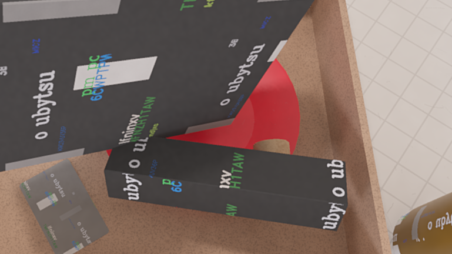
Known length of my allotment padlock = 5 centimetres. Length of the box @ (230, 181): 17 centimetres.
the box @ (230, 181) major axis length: 17 centimetres
